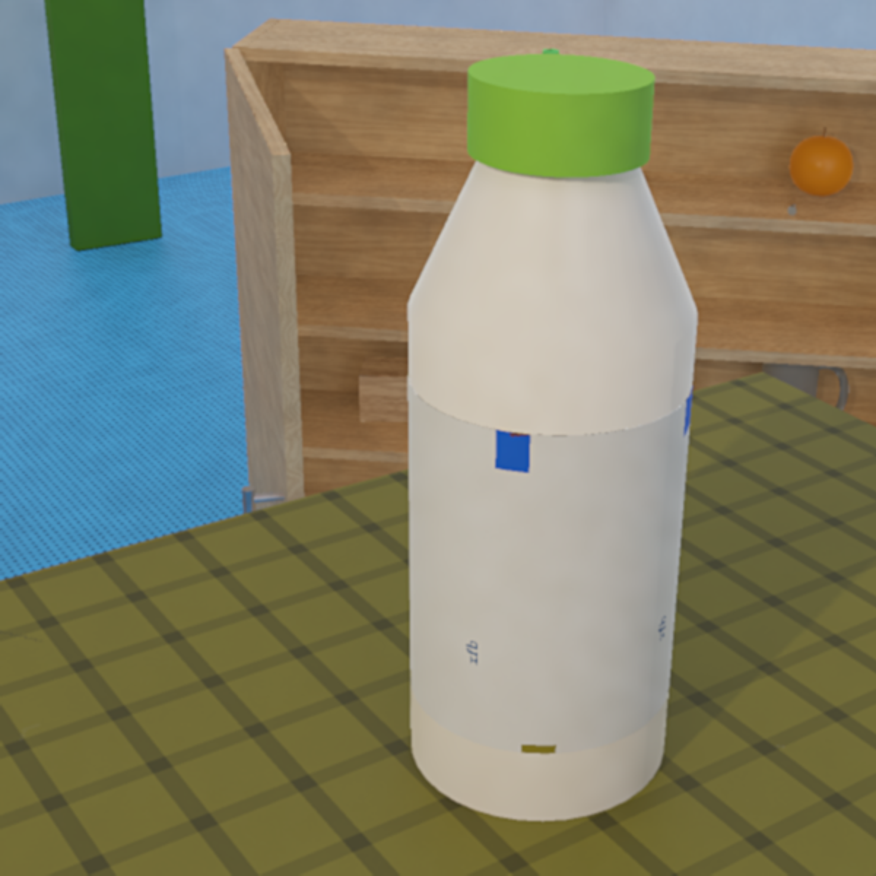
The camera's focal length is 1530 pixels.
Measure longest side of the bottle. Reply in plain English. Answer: The span of the bottle along its longest direction is 135 mm.
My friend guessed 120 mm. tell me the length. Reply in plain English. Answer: The true length of the bottle, not its pixel size, is 135 mm.
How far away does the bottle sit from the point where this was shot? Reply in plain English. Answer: The bottle is at a depth of 247 mm.
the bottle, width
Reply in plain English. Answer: The width of the bottle is 48 mm.
